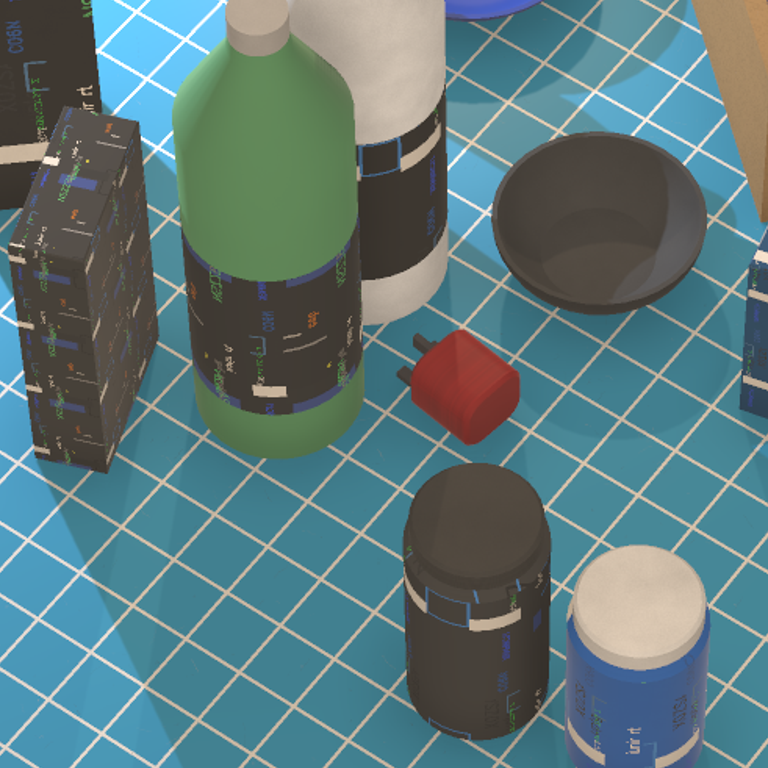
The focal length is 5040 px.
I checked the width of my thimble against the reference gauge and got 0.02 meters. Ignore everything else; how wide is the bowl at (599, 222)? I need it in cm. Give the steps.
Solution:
Depth ≈ 264.8 cm
Opposite edges: (491, 223), (706, 223)
Size in pixels = 706 − 491 = 215 px
True size = depth × size in pixels ÷ focal length = 264.8 × 215 ÷ 5040 = 11.3 cm
